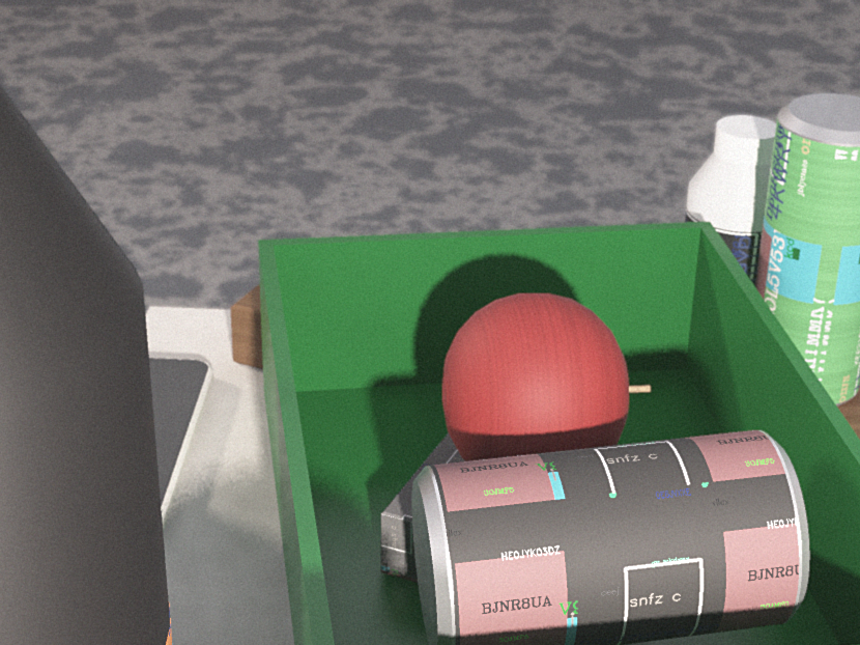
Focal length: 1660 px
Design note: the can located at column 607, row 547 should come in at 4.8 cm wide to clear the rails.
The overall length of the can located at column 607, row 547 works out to 12.7 cm.
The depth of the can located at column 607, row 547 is 52 cm.
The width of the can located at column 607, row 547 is 6.4 cm.
